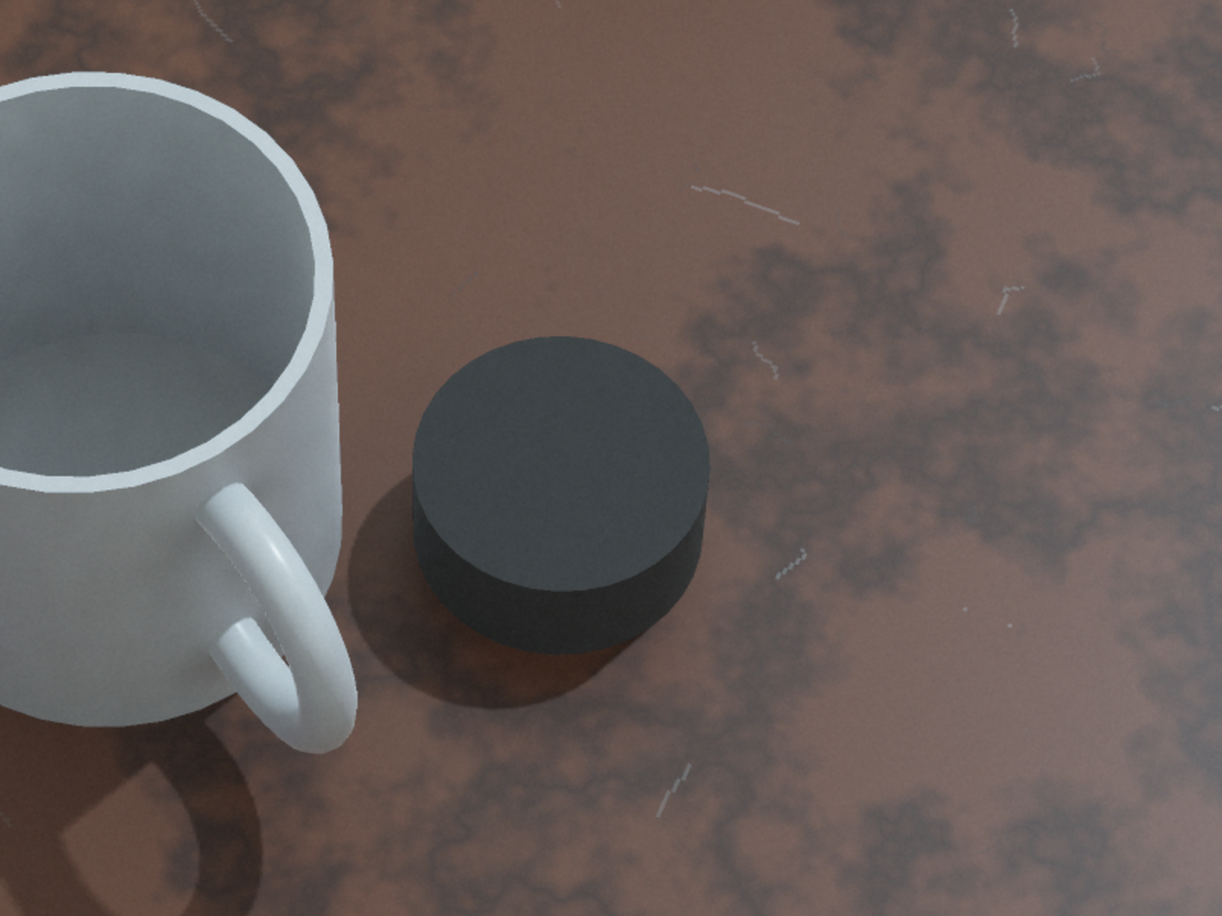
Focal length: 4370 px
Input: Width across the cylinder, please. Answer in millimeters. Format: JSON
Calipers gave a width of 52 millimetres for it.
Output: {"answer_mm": 52}
